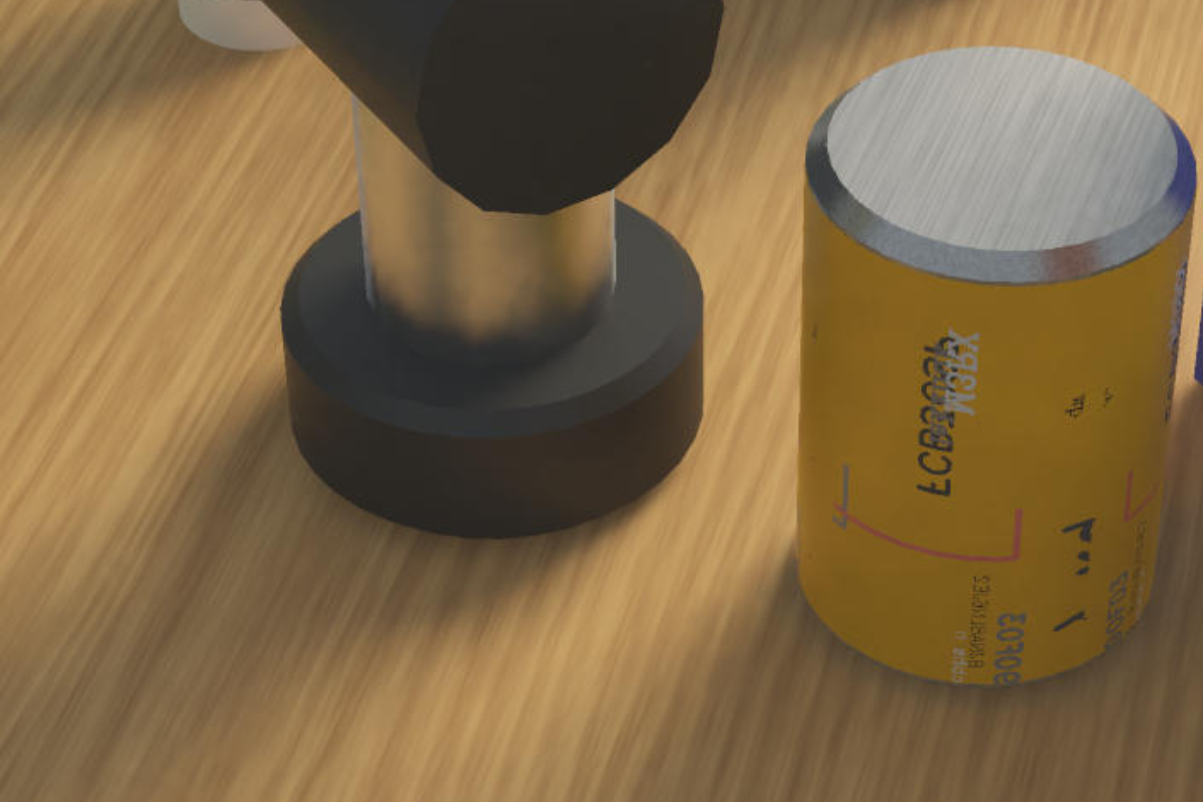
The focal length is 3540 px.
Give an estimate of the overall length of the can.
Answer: Approximately 12.6 centimetres.
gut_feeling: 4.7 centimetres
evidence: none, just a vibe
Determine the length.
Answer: Approximately 12.6 centimetres.
